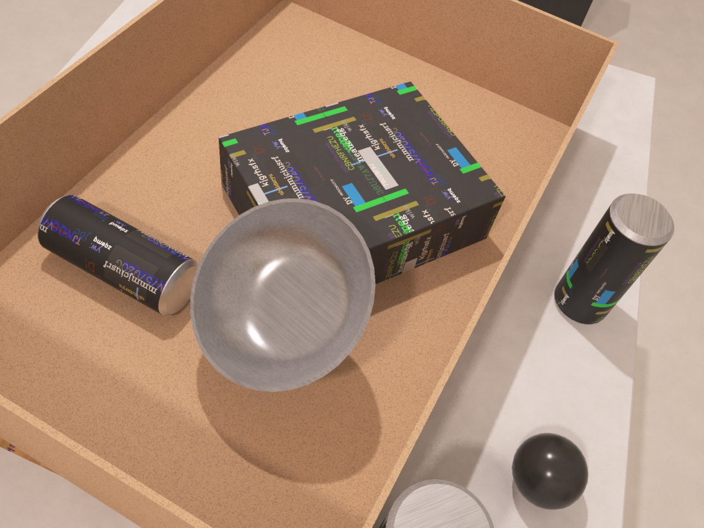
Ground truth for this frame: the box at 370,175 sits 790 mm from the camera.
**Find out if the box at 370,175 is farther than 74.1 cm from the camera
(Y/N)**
Y

